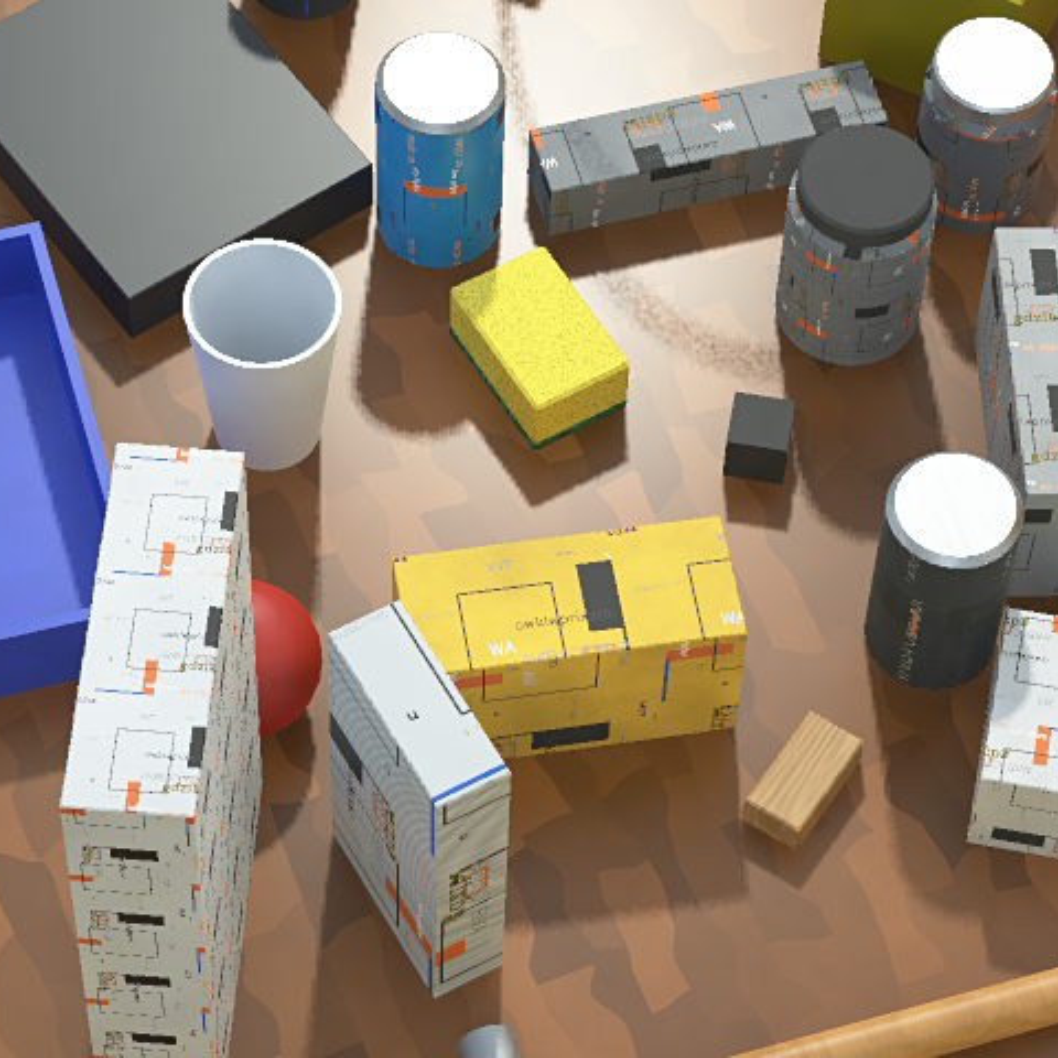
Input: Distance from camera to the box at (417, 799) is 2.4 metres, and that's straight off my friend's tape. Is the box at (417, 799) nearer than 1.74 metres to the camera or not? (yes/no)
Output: No
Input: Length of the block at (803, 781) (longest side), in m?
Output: About 0.08 metres
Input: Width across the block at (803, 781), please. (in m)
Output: About 0.04 metres
